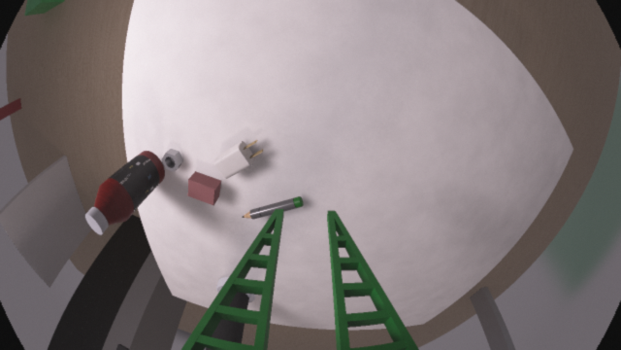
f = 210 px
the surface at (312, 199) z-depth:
0.27 meters.
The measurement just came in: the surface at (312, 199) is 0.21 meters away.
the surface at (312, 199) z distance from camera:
0.21 meters.
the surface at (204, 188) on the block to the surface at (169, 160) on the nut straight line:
0.05 meters.
